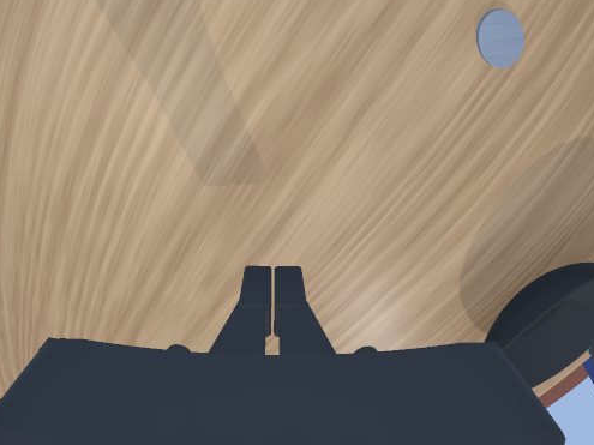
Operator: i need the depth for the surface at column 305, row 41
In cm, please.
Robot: Close to 8.9 centimeters.
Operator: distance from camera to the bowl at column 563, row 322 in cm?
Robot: The depth is 18.3 centimeters.
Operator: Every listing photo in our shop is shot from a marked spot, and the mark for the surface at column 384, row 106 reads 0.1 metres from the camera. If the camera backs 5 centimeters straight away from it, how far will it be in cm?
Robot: It works out to 15 centimeters.
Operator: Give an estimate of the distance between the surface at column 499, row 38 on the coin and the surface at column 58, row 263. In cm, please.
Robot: 19.1 centimeters
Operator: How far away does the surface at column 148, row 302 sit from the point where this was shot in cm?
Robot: Depth: 14 centimeters.
